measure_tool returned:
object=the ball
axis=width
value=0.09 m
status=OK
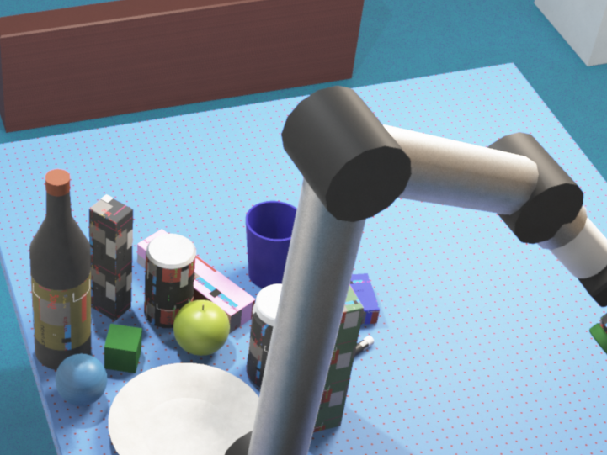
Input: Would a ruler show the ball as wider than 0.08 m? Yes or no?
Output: Yes
